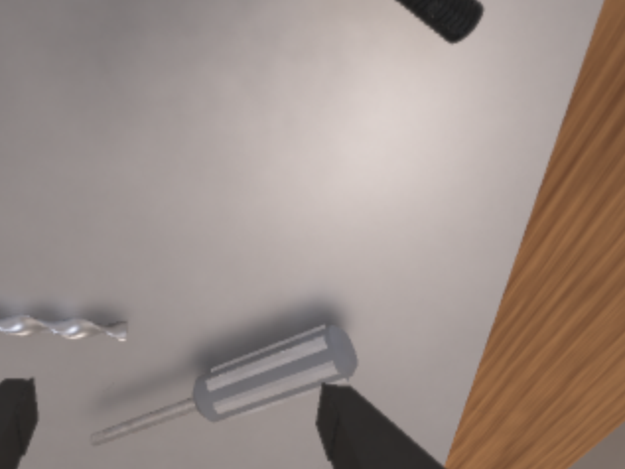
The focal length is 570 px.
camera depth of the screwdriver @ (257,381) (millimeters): 221
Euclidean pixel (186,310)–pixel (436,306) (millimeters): 95
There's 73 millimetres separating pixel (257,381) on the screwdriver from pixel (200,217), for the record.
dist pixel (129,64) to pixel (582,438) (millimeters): 283
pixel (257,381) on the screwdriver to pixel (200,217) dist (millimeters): 73
